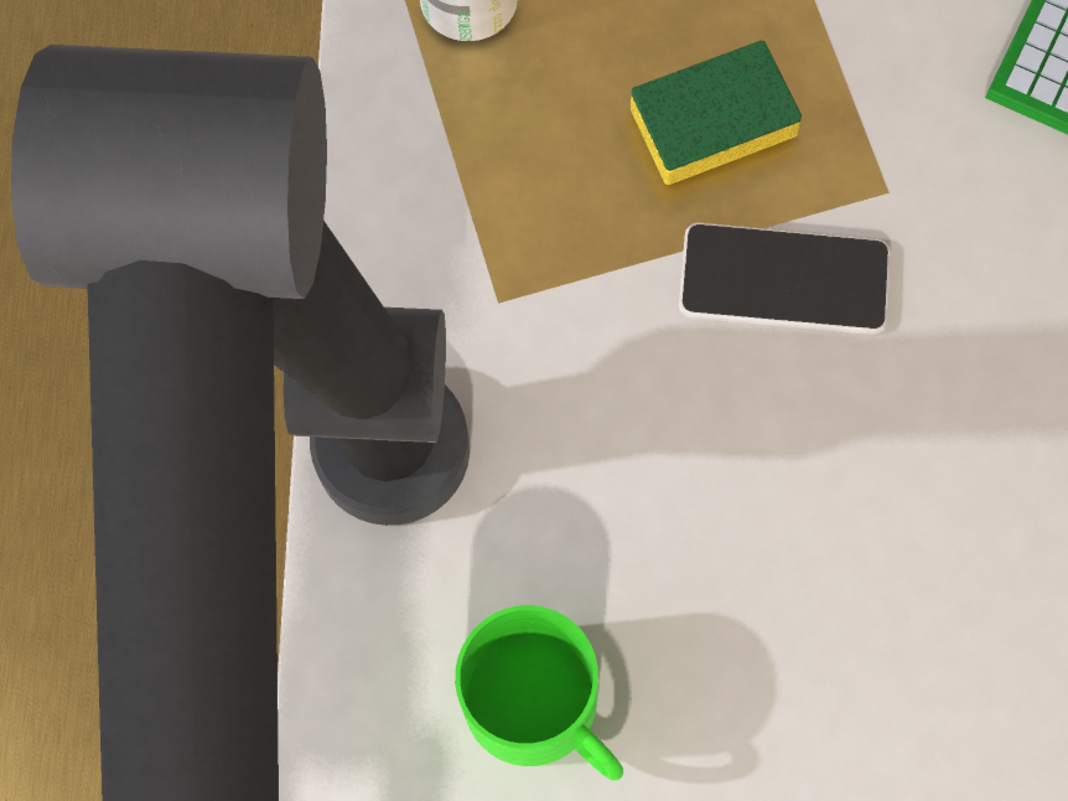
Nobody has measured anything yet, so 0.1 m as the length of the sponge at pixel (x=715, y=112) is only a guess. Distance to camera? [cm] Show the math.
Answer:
Actual size ≈ 10.7 cm
Edge pixels: (644, 138), (785, 85)
Size in pixels = √((785 − 644)² + (138 − 85)²) = 151 px
Focal length ≈ 1950 px
Distance = focal length × actual size / size in pixels = 1950 × 10.7 / 151 = 138.2 cm
